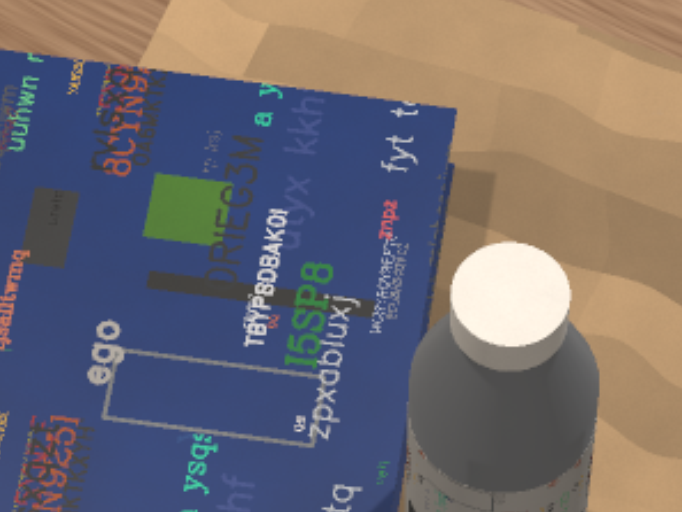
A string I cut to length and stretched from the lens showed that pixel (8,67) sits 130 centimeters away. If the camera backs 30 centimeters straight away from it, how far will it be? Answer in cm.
Going by the figure you gave, it's 160 centimeters.
